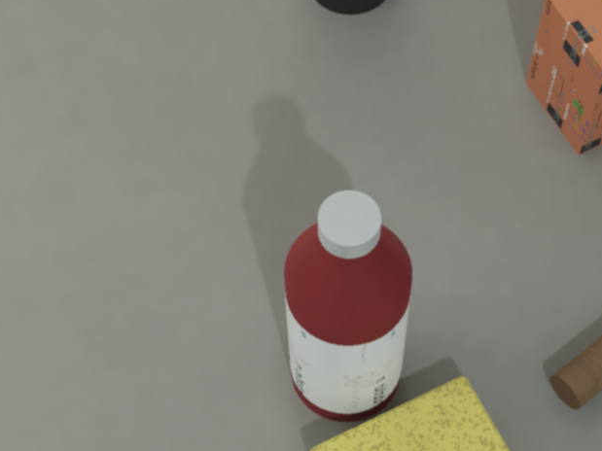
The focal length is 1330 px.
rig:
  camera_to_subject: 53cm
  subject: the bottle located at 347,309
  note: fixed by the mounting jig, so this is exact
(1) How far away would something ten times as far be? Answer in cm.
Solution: 530
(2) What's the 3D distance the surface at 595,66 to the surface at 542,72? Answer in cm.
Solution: 6
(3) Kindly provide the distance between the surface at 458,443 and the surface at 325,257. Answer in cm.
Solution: 13.2
